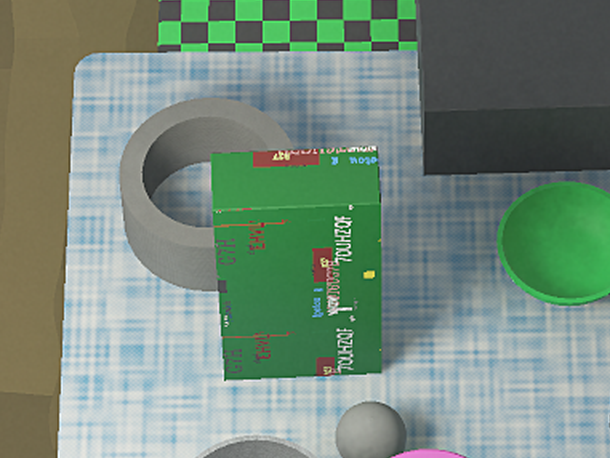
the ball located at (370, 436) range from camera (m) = 2.12
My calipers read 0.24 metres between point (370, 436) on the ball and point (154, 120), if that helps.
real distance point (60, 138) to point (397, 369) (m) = 1.04
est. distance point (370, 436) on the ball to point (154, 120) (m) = 0.24
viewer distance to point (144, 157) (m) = 2.23
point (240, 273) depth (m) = 2.1
